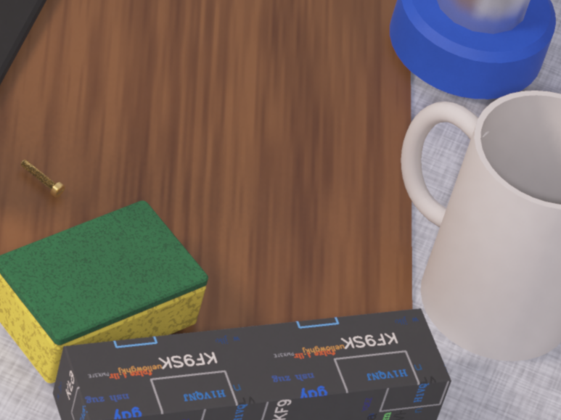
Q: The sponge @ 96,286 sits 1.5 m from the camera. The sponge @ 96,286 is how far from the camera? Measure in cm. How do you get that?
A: Distance from the camera = 150.0 cm (from the question)
So the depth is 150.0 cm.
